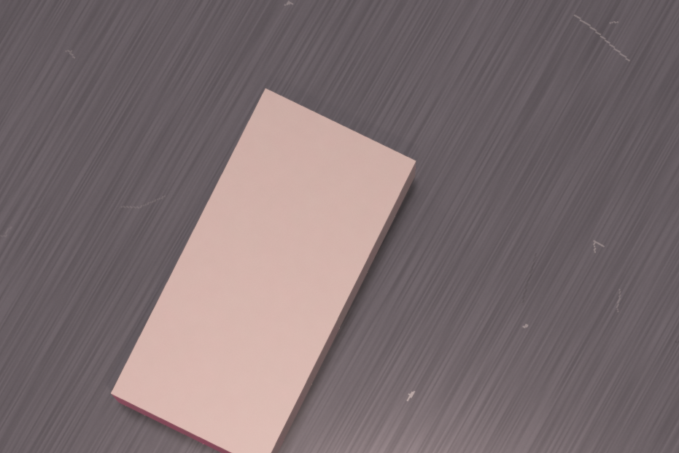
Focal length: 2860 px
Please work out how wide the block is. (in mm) 52 millimetres.
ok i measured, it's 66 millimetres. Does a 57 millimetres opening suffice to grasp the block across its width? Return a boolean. False
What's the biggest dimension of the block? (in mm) 132 millimetres.
